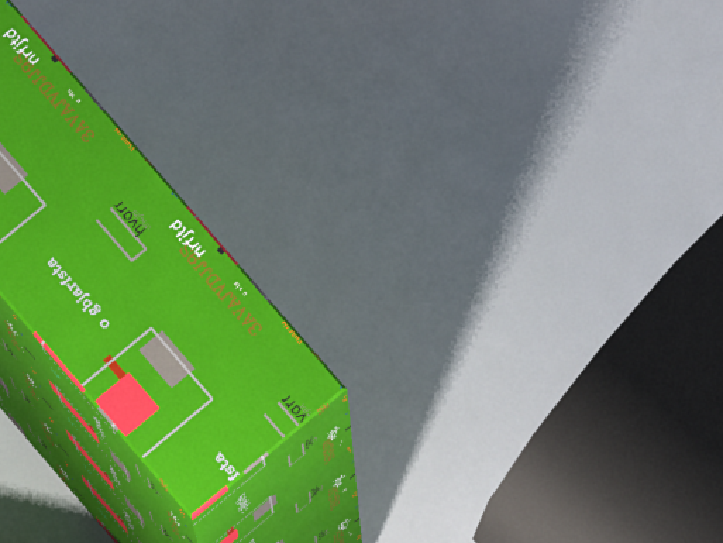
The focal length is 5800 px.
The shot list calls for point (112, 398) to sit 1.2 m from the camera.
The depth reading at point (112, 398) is 1.5 m.
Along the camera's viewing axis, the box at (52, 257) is 1.5 m out.
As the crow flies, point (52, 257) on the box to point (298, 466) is 0.1 m.
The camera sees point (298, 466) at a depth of 1.6 m.
